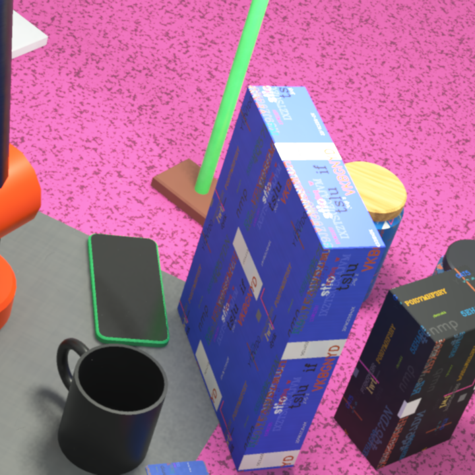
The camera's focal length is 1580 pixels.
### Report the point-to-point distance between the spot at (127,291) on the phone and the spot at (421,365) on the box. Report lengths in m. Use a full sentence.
The straight-line distance between the spot at (127,291) on the phone and the spot at (421,365) on the box is 0.31 m.

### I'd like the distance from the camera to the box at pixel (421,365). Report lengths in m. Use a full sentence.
In camera coordinates, the box at pixel (421,365) has a depth of 1.34 m.

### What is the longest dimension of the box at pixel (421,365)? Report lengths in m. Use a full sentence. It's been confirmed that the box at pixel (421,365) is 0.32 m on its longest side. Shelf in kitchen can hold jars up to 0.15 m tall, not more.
The span of the box at pixel (421,365) along its longest direction is 0.32 m.

